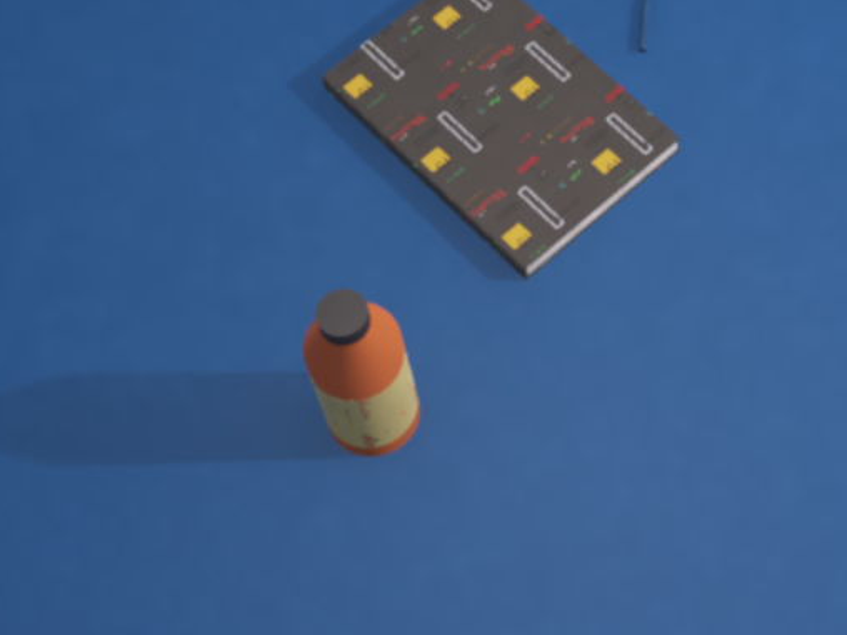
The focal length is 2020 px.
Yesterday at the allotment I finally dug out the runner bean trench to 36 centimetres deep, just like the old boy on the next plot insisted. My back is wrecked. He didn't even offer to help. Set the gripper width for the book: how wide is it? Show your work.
Depth ≈ 136.2 cm
Opposite edges: (430, 187), (570, 41)
Span in pixels = sqrt((570 - 430)^2 + (187 - 41)^2) = 202 px
Physical span = depth * span in pixels / focal length = 136.2 * 202 / 2020 = 13.6 cm
